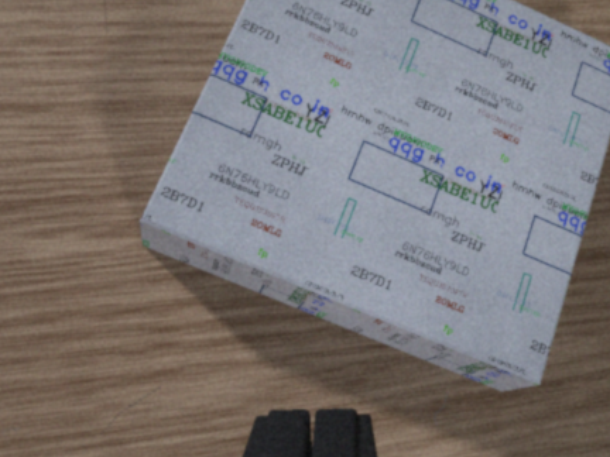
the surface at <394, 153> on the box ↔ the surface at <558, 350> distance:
8 cm
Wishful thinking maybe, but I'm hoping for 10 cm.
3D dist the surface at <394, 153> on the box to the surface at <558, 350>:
8 cm
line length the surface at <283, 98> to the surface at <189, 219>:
4.1 cm
